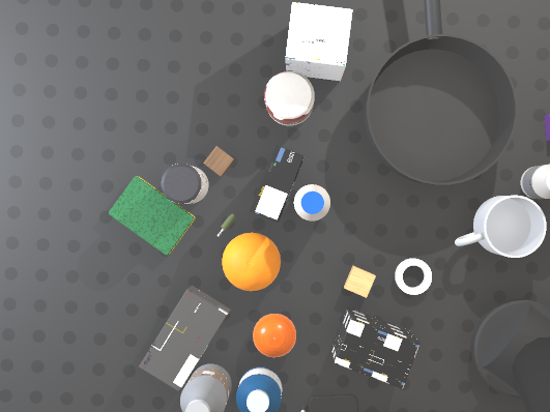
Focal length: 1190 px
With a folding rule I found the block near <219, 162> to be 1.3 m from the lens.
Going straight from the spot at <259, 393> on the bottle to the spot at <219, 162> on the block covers 0.26 m.
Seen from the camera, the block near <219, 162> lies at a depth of 1.3 m.
